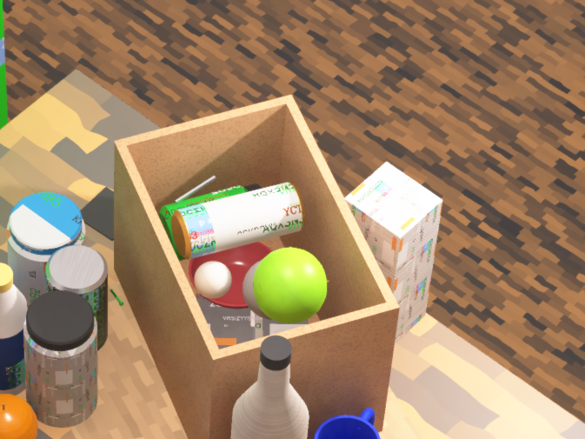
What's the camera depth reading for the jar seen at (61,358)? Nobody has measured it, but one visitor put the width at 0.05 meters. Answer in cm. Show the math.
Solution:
Physical size ≈ 7.5 cm
Edges: (24, 359), (97, 358)
Apparent size = √((97 - 24)² + (359 - 358)²) = 73 px
Focal length ≈ 2790 px
Depth = focal length · physical size / apparent size = 2790 · 7.5 / 73 = 286.6 cm
